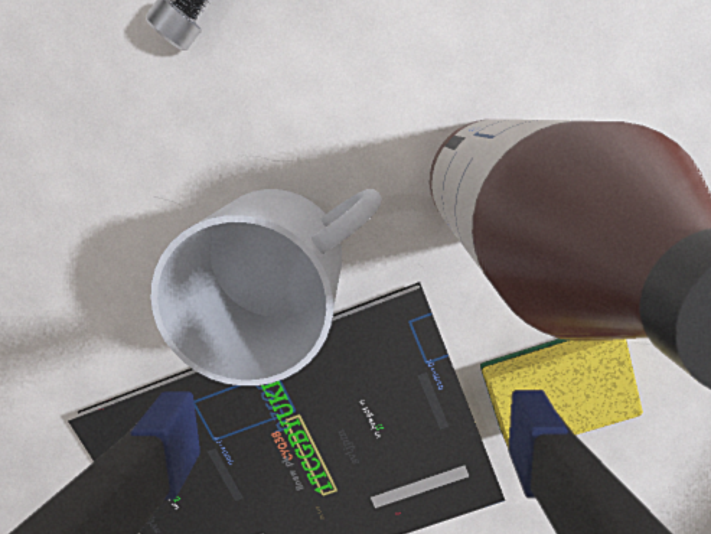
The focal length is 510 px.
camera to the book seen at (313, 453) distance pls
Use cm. roughly 34.6 cm
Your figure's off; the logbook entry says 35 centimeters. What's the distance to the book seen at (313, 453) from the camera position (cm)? 35 cm
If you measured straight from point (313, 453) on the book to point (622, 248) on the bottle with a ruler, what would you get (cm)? roughly 28.3 cm
